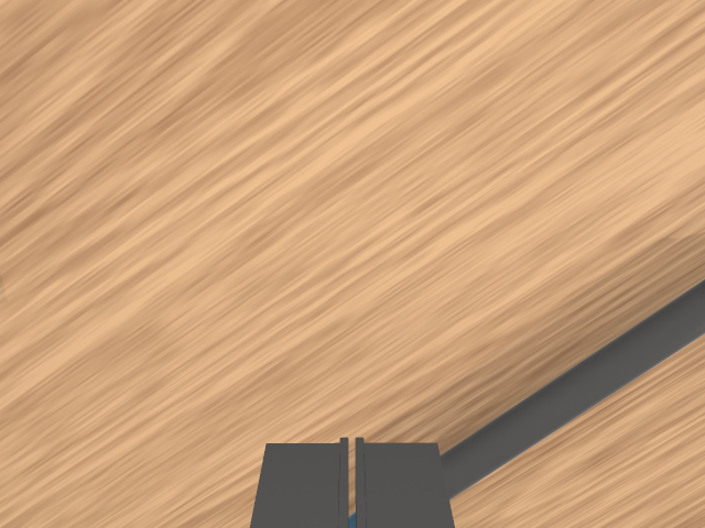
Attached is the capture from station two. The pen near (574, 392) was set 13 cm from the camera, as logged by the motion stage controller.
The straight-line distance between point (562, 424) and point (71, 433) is 10 cm.
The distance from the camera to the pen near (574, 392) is 13 cm.
